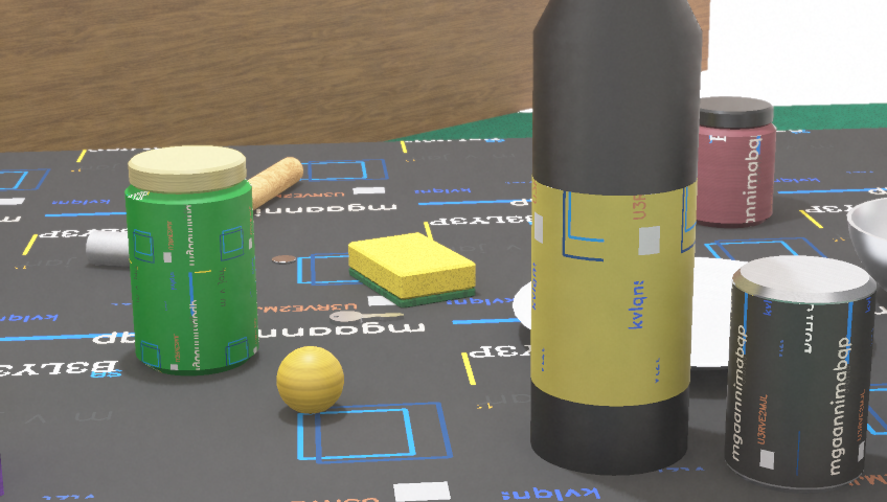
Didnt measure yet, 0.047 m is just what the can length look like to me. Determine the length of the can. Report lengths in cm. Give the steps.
Distance from the camera ≈ 84.1 cm
Edges: (795, 493), (805, 256)
Size in the image = √((805 − 795)² + (493 − 256)²) = 237 px
Focal length ≈ 1600 px
Real size = distance from the camera × size in the image ÷ focal length = 84.1 × 237 ÷ 1600 = 12.5 cm
